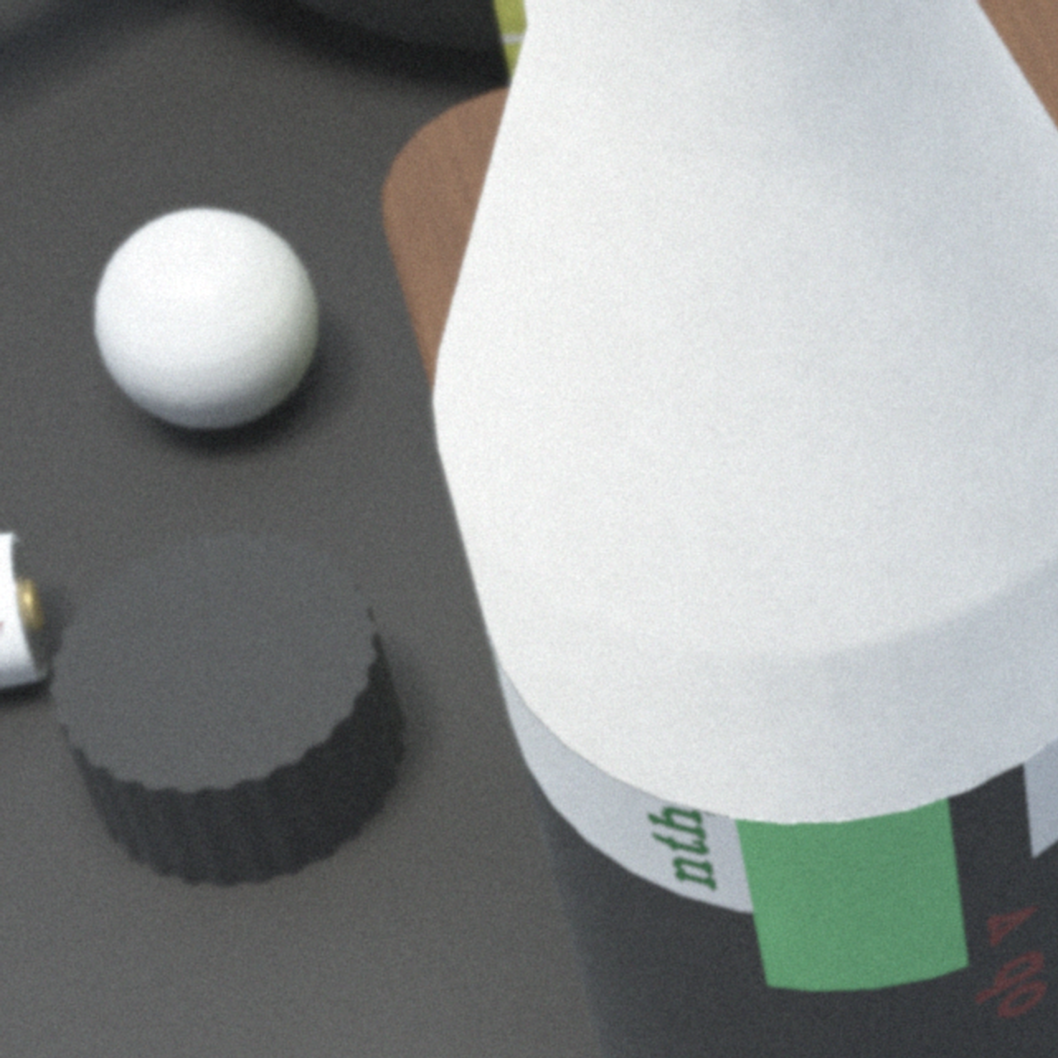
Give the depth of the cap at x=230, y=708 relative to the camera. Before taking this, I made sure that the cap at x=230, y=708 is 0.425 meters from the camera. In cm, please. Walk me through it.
Distance ~ 42.5 cm (your figure)
No estimate is needed, so the answer is 42.5 cm.
